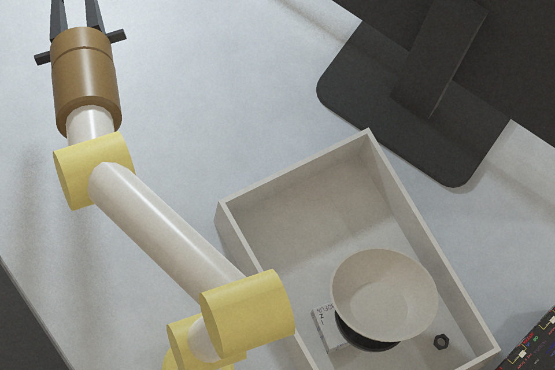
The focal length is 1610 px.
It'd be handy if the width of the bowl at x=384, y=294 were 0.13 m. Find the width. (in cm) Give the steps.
Depth: about 180.7 cm
Edge pixels: (346, 256), (421, 332)
Apparent size = sqrt((421 - 346)^2 + (332 - 256)^2) = 107 px
Actual size = depth * apparent size / focal length = 180.7 * 107 / 1610 = 12.0 cm
